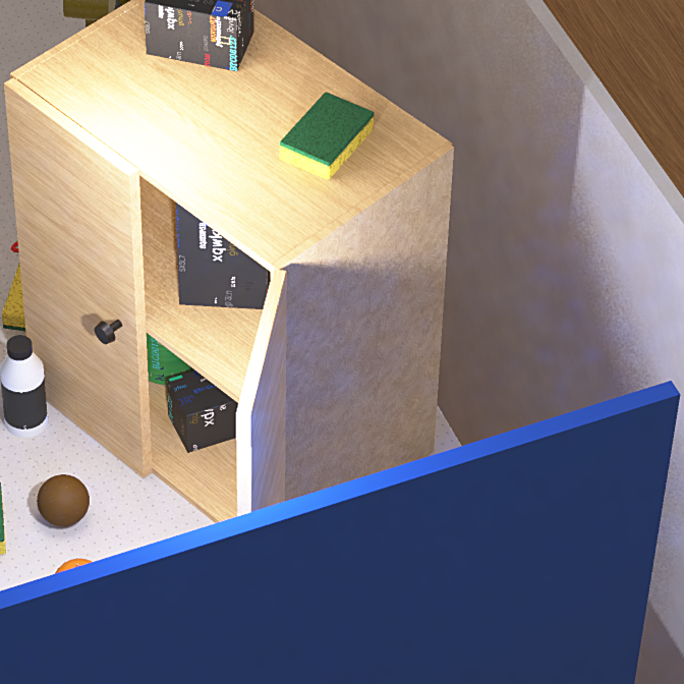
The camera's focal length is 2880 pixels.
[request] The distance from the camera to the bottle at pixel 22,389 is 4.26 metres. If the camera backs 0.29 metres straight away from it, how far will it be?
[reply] 4.55 metres.
